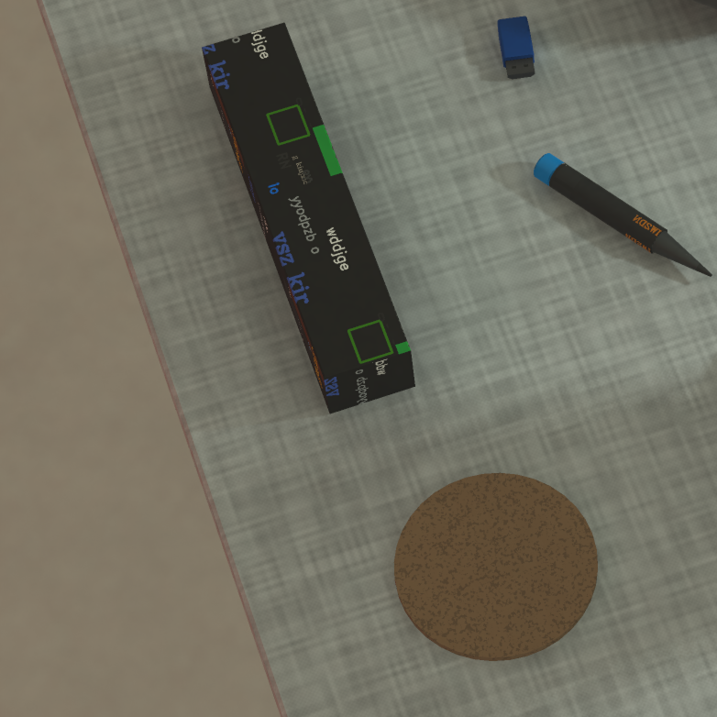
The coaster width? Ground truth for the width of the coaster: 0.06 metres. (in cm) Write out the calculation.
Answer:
Physical span = 6.0 cm (as stated)
There's nothing to calculate: the width is 6.0 cm.
